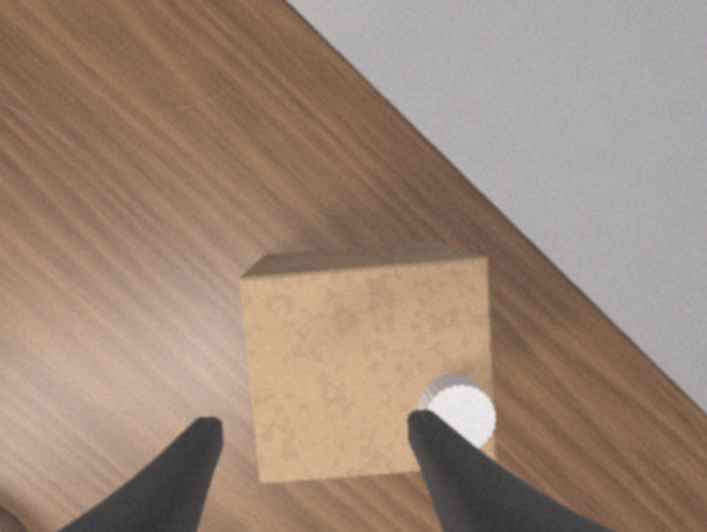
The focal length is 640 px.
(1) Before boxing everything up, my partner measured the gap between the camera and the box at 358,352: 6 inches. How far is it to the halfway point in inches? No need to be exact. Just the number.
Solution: 3
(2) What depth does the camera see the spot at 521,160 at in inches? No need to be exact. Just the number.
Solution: 38
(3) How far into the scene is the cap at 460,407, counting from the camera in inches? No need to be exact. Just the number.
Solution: 6
